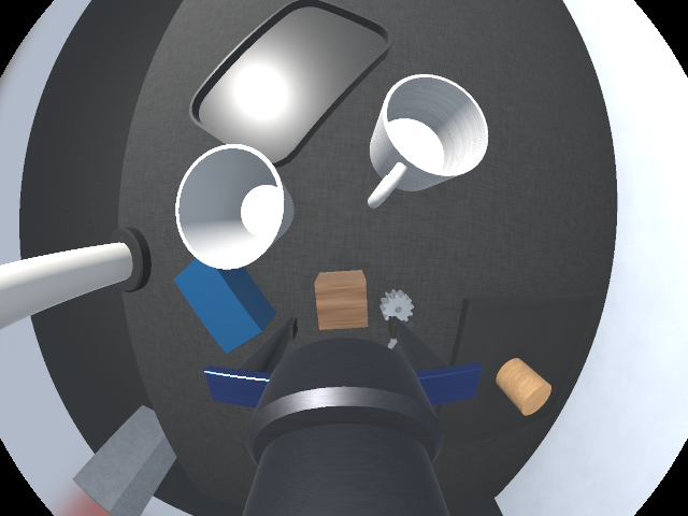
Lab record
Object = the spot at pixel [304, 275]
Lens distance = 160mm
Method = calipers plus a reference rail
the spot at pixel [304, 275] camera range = 160mm
